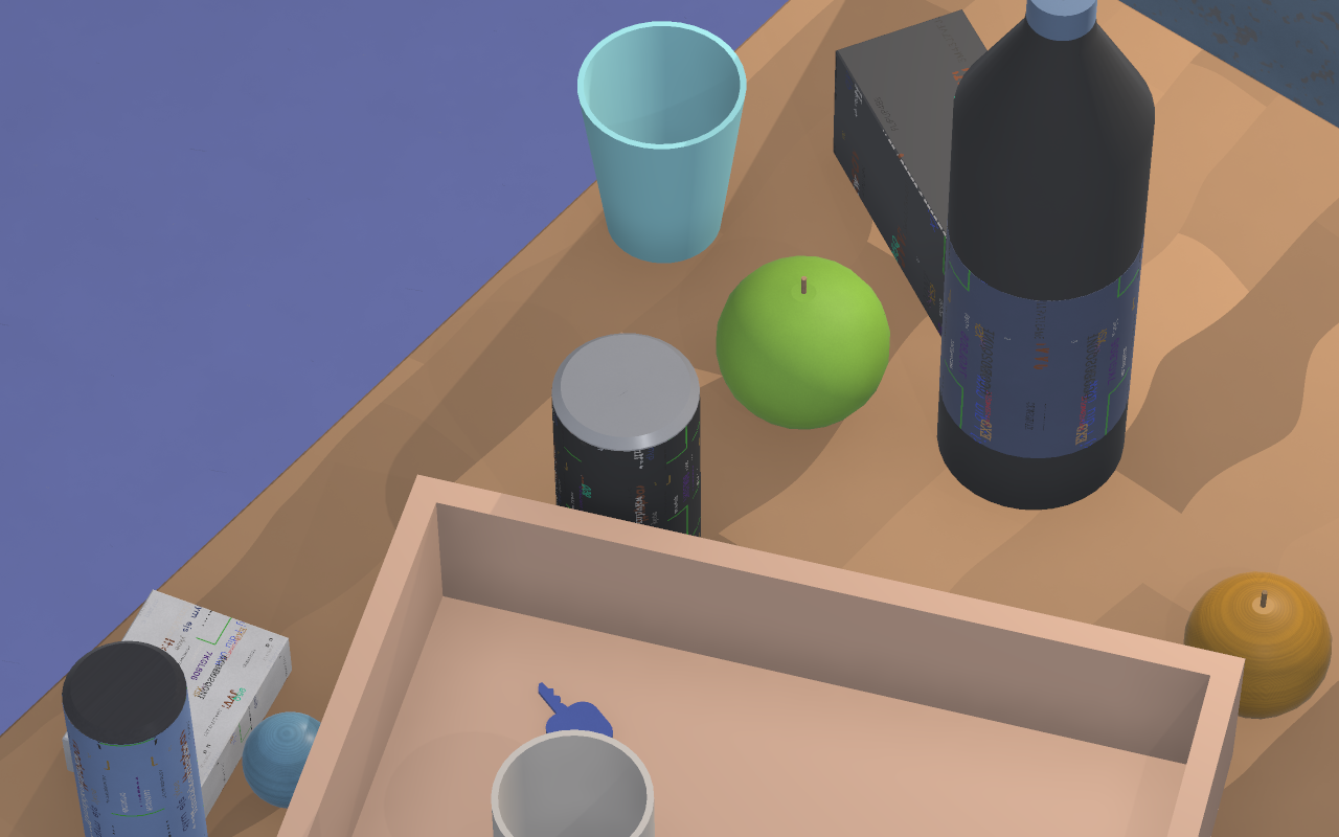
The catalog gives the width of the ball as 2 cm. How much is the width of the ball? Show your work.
Actual span = 2.0 cm, as given
There's nothing to calculate: the width is 2.0 cm.
